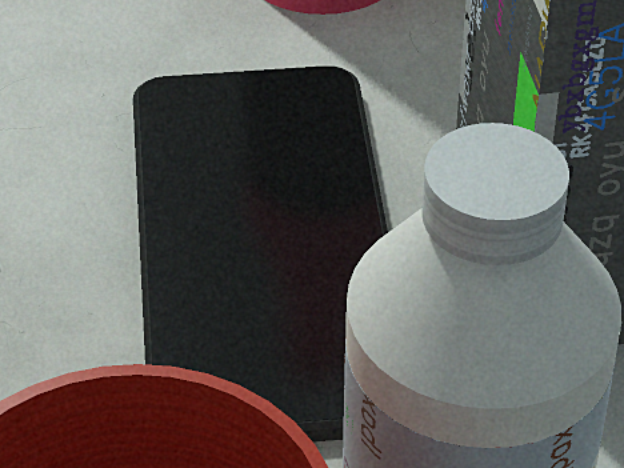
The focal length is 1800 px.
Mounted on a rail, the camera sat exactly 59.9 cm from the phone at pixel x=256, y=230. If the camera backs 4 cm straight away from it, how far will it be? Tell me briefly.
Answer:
That comes to 63.9 cm.
